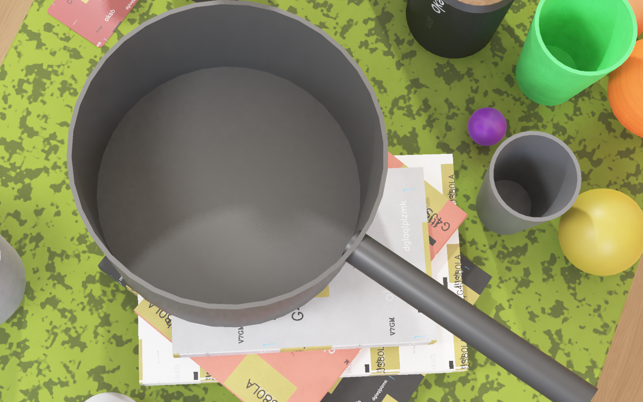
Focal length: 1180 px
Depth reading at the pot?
Depth: 84.6 centimeters.
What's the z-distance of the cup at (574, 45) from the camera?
Looks like 94.7 centimeters.
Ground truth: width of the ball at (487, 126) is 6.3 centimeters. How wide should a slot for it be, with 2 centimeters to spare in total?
It works out to 8.3 centimeters.
